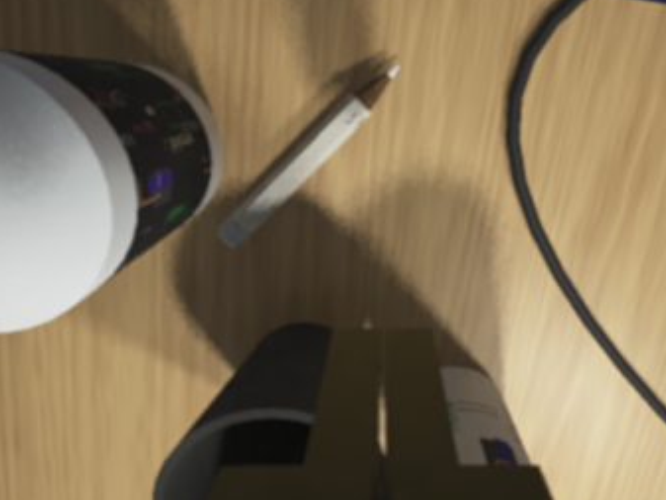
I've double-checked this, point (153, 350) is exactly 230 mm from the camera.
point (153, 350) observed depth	230 mm
